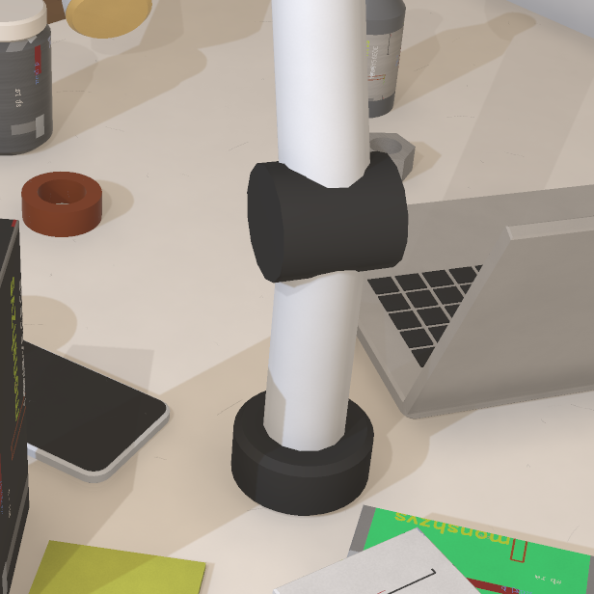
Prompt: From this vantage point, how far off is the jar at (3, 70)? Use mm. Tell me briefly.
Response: Roughly 1017 mm.

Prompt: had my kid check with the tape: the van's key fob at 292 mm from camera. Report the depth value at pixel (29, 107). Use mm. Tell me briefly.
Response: Around 1041 mm.

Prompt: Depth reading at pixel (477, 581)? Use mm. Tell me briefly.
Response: I'd estimate 704 mm.

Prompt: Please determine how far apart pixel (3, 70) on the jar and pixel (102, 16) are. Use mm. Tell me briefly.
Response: Around 134 mm, point to point.

